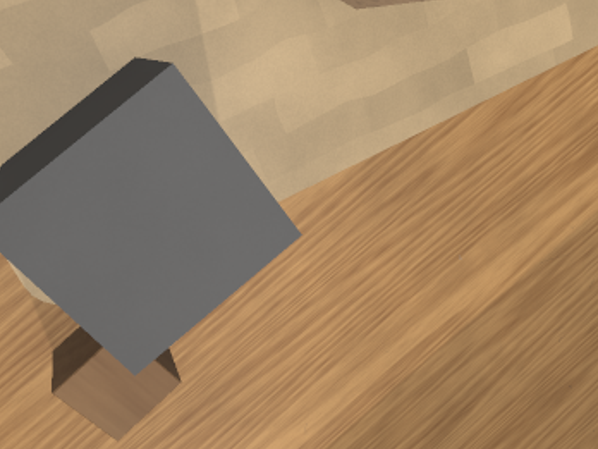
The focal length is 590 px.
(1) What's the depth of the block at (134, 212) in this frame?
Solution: Roughly 12.9 centimeters from the viewpoint.
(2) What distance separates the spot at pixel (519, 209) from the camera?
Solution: Close to 26.3 centimeters.
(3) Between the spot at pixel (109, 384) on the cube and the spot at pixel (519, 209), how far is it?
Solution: Looks like 18.6 centimeters.
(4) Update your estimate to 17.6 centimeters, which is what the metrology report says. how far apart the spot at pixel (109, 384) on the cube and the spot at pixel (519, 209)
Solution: From what you told me, 17.6 centimeters.
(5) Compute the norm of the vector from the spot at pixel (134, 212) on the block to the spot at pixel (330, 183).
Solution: It comes to 10.3 centimeters.
